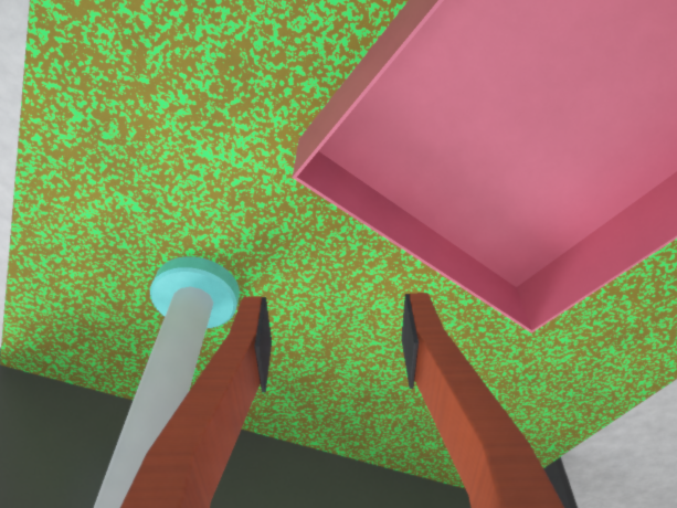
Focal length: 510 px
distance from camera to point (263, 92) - 16 inches
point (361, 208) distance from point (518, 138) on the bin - 5.7 inches
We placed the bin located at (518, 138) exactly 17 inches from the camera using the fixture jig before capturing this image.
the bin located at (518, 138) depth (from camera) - 17 inches
